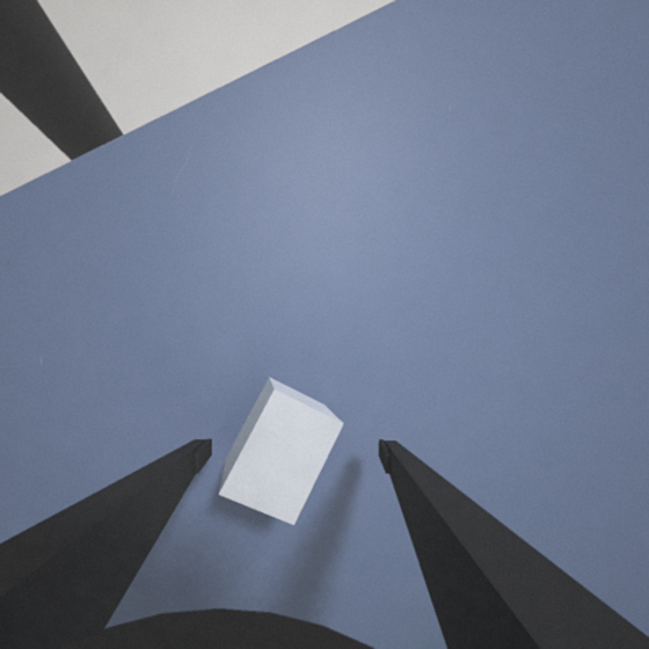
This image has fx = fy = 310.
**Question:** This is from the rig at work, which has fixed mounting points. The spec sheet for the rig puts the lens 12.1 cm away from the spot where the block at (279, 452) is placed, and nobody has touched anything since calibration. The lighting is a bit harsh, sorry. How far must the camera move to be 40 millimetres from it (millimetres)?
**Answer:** 81 millimetres

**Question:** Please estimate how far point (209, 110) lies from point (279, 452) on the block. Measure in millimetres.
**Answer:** 162 millimetres

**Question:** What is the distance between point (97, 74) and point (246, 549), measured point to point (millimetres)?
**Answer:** 1030 millimetres

